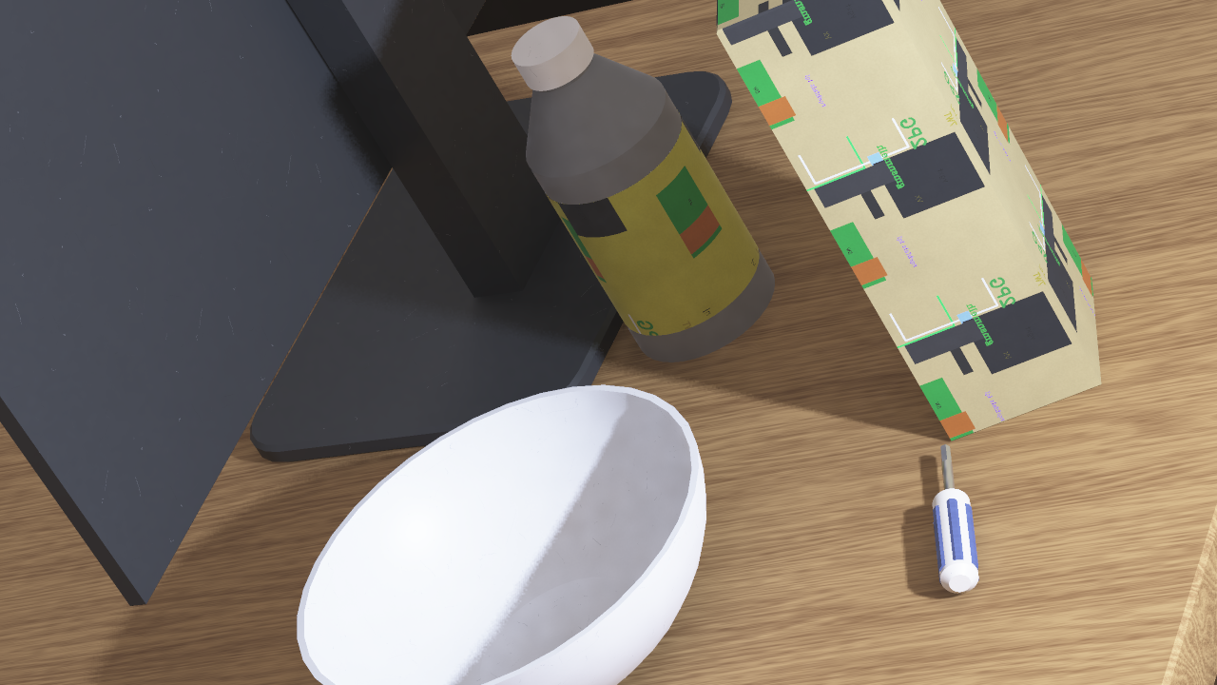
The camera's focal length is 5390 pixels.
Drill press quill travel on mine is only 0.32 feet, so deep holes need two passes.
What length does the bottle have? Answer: 0.5 feet
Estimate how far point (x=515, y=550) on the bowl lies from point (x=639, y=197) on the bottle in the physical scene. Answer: 0.5 feet
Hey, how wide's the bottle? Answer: 0.2 feet
